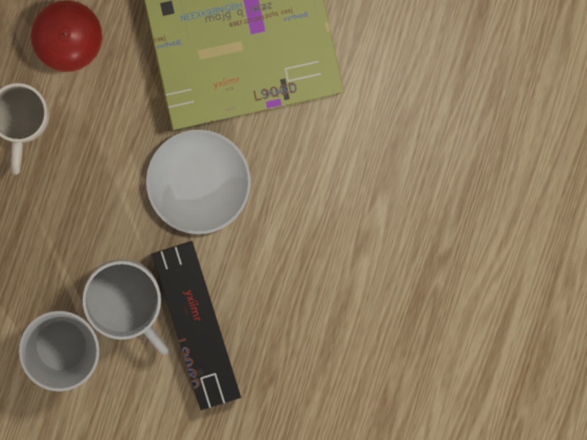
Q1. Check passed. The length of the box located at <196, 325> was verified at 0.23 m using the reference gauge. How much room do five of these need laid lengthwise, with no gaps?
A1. 1.15 m.

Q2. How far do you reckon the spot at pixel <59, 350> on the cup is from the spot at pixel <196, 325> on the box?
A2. ~0.2 m.

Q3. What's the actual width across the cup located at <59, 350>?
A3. ~0.11 m.

